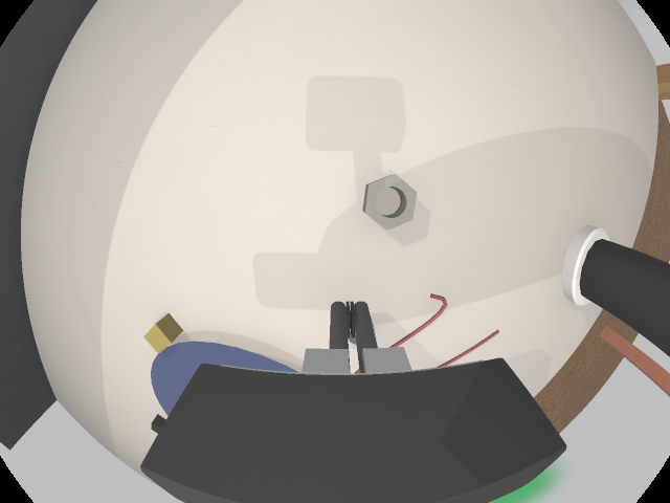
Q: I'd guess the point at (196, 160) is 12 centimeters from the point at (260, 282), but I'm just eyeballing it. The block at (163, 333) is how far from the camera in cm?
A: Its depth is about 17.6 centimeters.
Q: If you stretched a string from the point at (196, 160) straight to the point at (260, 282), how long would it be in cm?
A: Looks like 11 centimeters.
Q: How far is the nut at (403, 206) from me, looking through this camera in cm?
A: About 15.7 centimeters.
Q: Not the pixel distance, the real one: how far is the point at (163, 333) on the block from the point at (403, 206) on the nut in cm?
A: Estimated: 22.8 centimeters.
